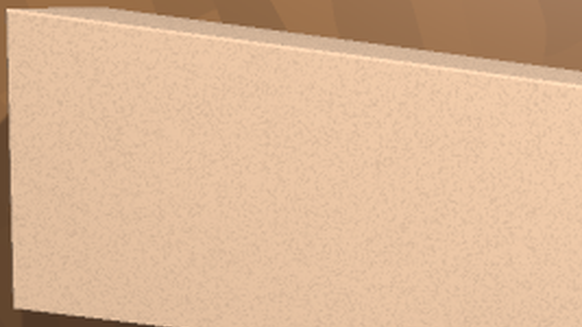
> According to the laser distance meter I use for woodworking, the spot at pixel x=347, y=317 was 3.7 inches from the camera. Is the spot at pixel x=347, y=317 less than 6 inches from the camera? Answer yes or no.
yes
